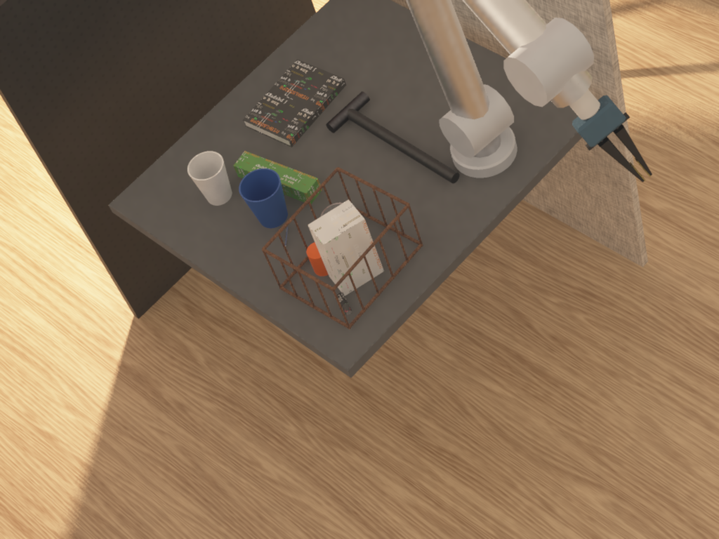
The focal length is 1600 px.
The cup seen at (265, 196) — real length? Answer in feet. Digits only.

0.4

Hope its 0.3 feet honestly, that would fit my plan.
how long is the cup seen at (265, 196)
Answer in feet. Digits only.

0.4

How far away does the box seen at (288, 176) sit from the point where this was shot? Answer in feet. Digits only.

11

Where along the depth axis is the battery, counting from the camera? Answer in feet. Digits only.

10.4

